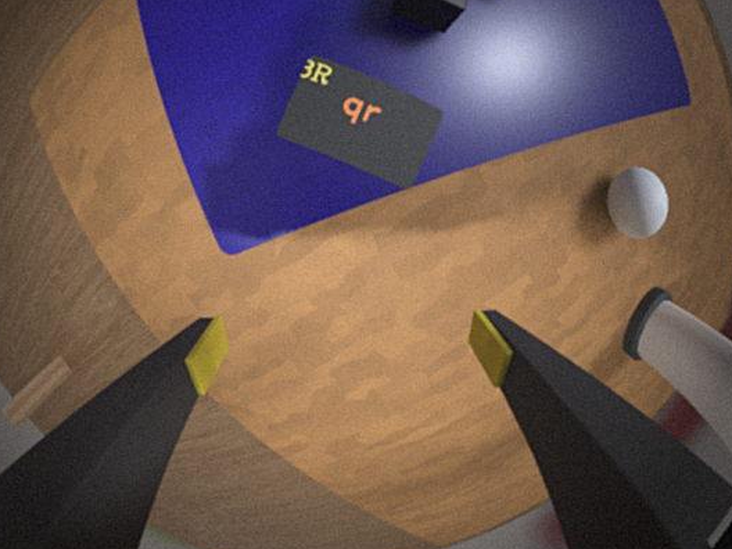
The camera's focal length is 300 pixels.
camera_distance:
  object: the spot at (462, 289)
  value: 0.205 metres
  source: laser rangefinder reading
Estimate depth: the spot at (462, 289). 0.205 metres from the camera.
